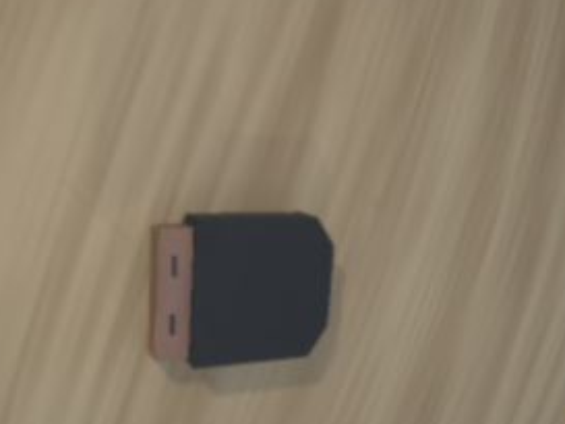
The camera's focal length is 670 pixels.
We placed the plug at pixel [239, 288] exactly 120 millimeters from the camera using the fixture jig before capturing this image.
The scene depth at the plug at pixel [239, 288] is 120 millimeters.
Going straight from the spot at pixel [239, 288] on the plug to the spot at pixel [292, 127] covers 33 millimeters.
